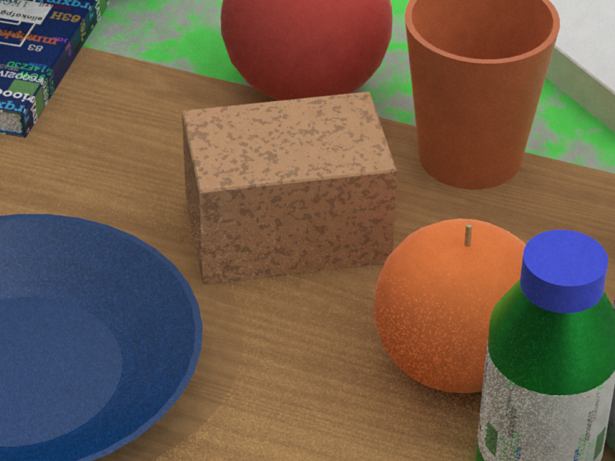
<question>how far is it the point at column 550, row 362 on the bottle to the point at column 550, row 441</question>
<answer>Measured point to point, the point at column 550, row 362 on the bottle and the point at column 550, row 441 are 1.5 inches apart.</answer>
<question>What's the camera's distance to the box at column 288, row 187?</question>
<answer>The camera sees the box at column 288, row 187 at a depth of 30.1 inches.</answer>
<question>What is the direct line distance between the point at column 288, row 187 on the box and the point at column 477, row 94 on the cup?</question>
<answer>The direct distance between the point at column 288, row 187 on the box and the point at column 477, row 94 on the cup works out to 3.9 inches.</answer>
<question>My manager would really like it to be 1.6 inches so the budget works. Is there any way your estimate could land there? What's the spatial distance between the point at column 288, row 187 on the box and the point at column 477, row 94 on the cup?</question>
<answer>Between the point at column 288, row 187 on the box and the point at column 477, row 94 on the cup, the distance is 3.9 inches.</answer>
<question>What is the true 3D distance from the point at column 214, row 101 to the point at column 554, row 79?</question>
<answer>Measured point to point, the point at column 214, row 101 and the point at column 554, row 79 are 6.7 inches apart.</answer>
